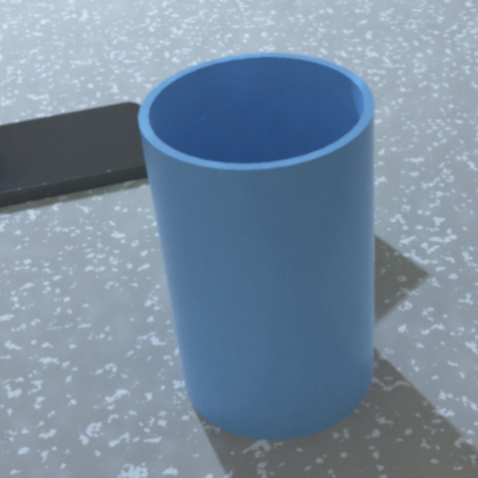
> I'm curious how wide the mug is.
68 mm
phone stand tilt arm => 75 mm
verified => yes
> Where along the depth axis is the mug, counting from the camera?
267 mm
